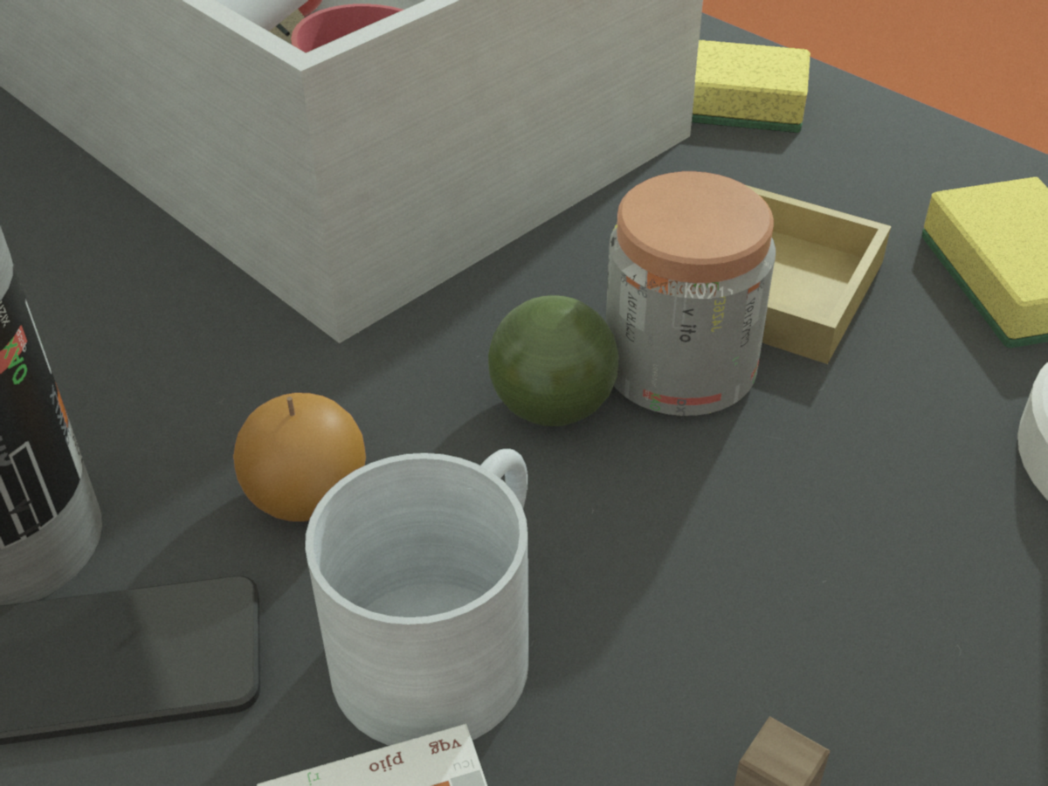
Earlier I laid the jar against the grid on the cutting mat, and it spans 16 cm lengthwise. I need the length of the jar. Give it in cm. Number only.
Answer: 16
